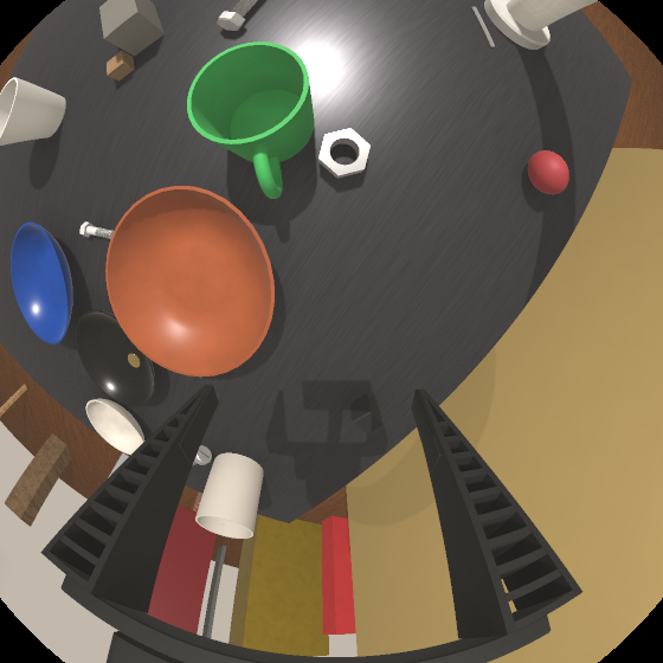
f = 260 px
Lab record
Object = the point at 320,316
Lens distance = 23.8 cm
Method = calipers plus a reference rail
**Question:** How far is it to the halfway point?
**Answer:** 11.9 cm

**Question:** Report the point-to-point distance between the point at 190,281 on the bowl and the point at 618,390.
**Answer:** 50.5 cm

